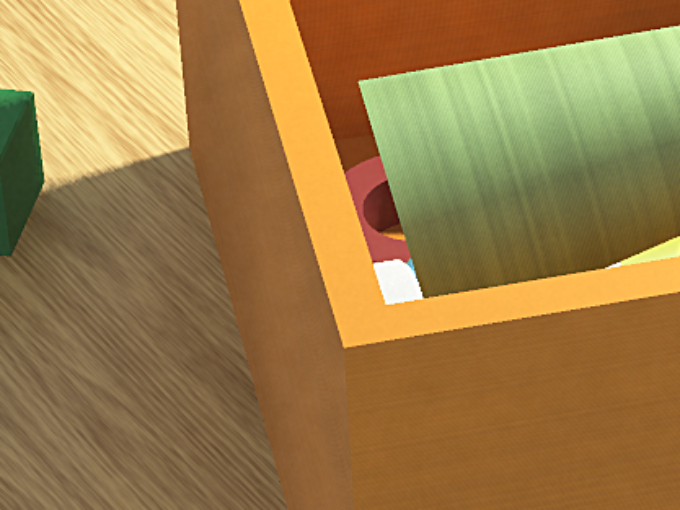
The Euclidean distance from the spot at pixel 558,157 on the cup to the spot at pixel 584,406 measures 6.7 cm.
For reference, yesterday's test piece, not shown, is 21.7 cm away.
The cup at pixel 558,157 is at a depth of 95.9 cm.
